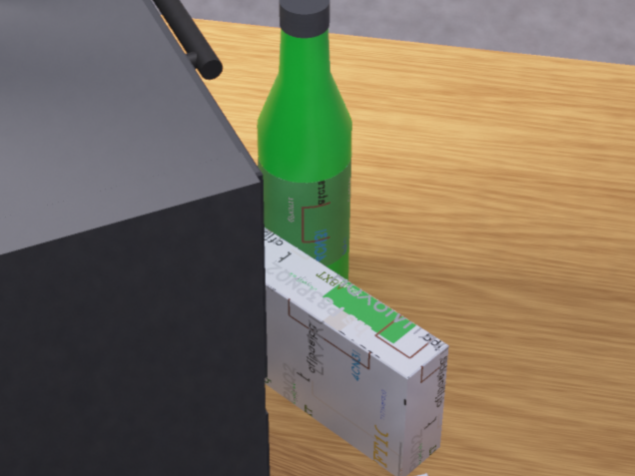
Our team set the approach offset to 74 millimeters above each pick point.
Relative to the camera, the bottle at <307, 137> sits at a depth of 1000 millimeters.
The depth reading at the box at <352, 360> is 960 millimeters.
